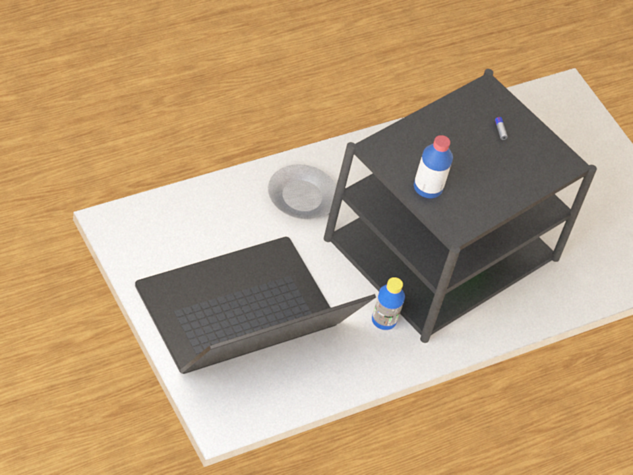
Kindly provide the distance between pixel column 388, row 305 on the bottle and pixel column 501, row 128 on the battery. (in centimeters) 43 centimetres
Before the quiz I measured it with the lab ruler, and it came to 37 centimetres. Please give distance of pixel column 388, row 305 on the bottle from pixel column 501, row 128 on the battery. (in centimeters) 37 centimetres
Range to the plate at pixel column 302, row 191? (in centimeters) 347 centimetres
